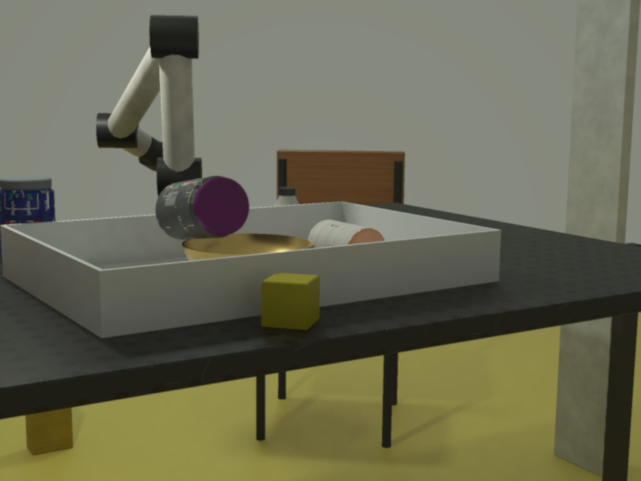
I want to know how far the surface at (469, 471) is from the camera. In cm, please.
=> 255.3
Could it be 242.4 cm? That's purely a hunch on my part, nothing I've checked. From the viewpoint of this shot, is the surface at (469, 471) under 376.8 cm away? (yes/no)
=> yes
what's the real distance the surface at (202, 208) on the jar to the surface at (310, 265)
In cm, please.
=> 18.1
